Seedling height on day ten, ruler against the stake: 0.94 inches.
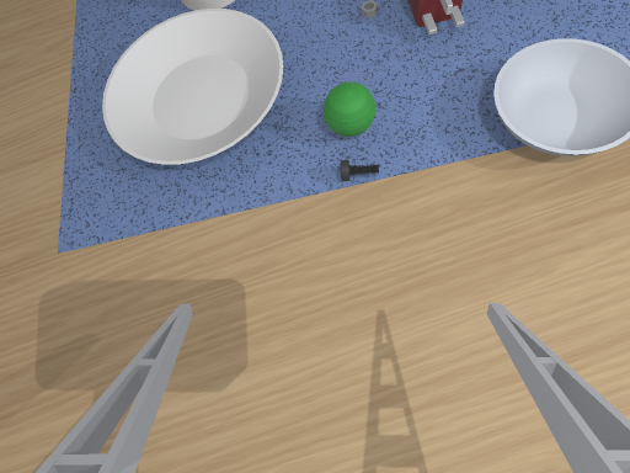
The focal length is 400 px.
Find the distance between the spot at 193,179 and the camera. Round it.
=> 13 inches
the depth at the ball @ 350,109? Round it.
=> 11 inches
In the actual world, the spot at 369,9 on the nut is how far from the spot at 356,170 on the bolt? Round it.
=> 7 inches
